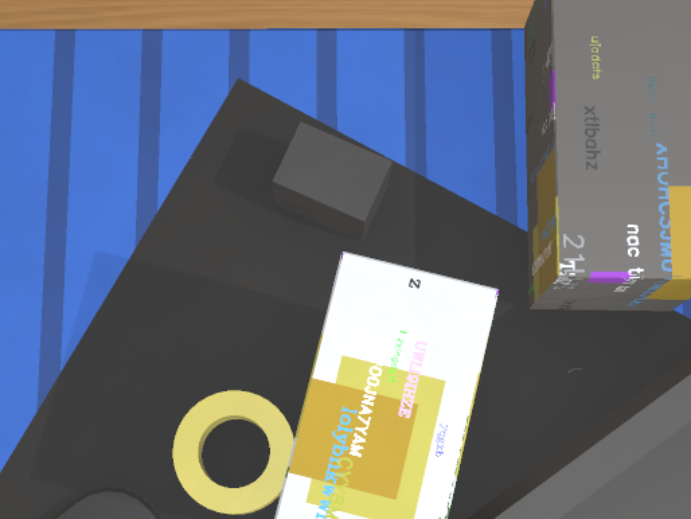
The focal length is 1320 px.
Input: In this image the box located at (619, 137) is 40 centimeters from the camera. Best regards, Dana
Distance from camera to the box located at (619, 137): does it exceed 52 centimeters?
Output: no
